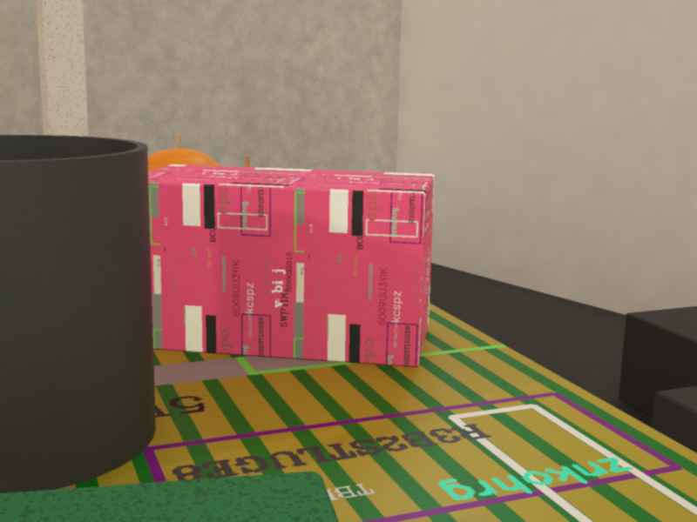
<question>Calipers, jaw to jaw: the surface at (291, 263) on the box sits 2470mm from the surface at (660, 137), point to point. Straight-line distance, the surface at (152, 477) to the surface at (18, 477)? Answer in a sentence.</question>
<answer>In the real scene, the surface at (152, 477) and the surface at (18, 477) are separated by 30mm, point to point.</answer>
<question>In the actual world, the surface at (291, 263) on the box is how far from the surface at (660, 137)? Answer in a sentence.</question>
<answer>In the real scene, the surface at (291, 263) on the box and the surface at (660, 137) are separated by 2470mm, point to point.</answer>
